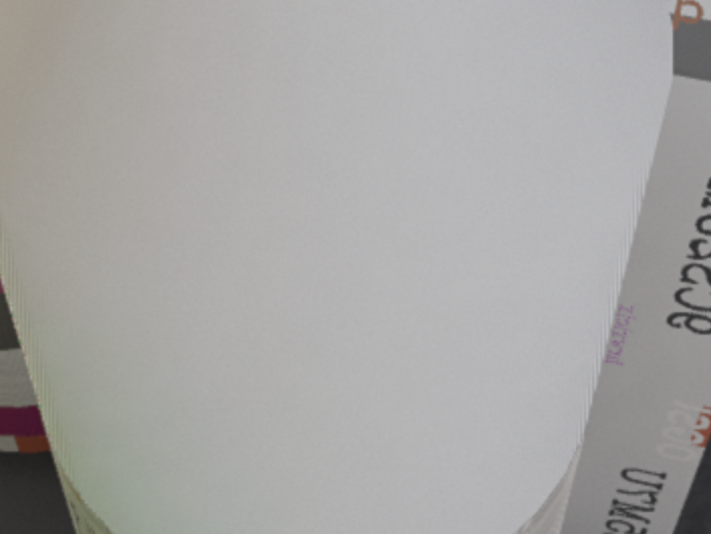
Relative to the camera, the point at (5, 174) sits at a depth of 201 mm.
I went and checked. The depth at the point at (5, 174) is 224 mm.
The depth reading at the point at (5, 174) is 224 mm.
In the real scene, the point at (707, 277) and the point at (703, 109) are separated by 53 mm, point to point.
